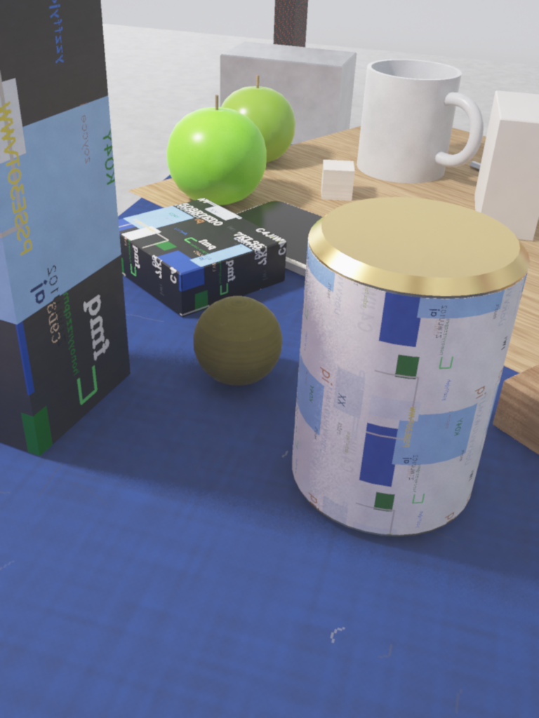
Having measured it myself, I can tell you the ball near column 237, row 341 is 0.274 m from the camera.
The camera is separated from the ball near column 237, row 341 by 0.274 m.
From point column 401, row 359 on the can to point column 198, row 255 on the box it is 0.173 m.
